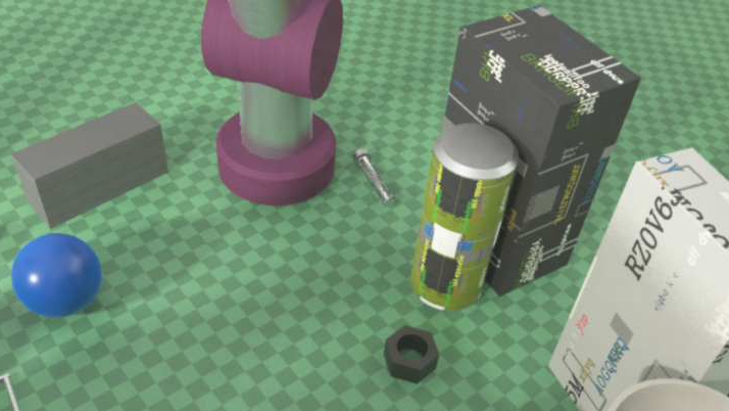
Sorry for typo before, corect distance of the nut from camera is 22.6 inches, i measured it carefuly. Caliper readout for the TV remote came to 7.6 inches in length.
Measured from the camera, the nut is 22.6 inches away.
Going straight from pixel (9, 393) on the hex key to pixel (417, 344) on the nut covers 11.5 inches.
